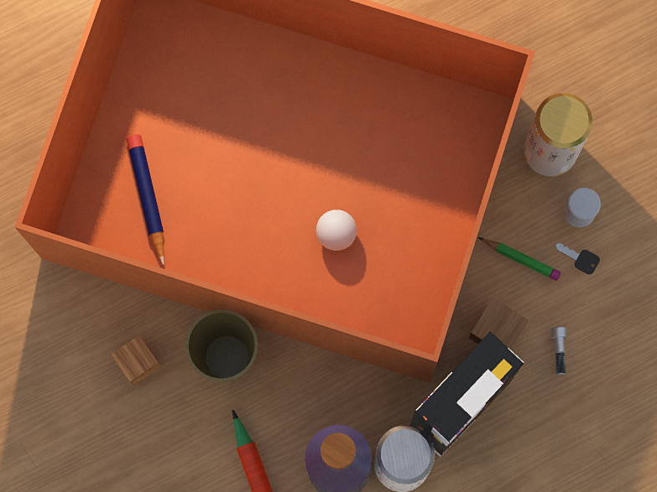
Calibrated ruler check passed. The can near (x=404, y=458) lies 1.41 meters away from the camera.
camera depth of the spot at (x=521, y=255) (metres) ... 1.53
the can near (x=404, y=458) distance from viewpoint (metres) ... 1.41
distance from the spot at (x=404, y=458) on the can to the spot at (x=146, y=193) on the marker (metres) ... 0.29
